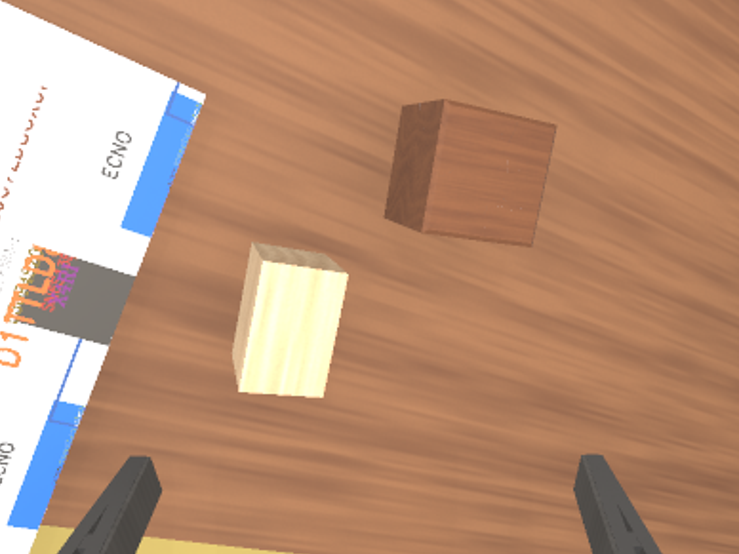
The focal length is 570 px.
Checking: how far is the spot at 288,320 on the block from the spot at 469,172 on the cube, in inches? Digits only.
2.2
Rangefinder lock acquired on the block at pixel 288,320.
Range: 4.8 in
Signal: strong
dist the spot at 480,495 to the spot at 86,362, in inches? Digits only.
4.7
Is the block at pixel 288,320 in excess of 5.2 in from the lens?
no
